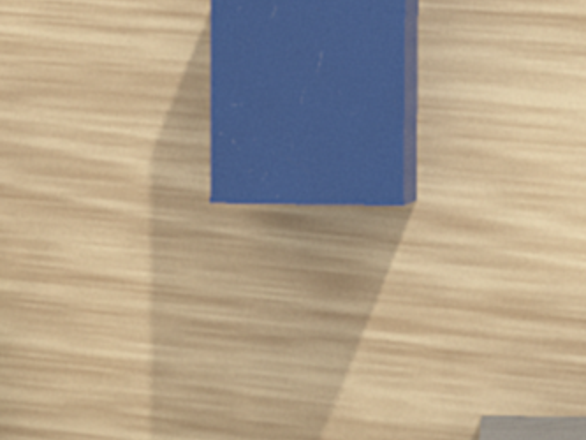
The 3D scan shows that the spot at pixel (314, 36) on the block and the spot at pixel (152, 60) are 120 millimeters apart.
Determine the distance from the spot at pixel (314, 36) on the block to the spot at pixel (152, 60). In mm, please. 120 millimeters.
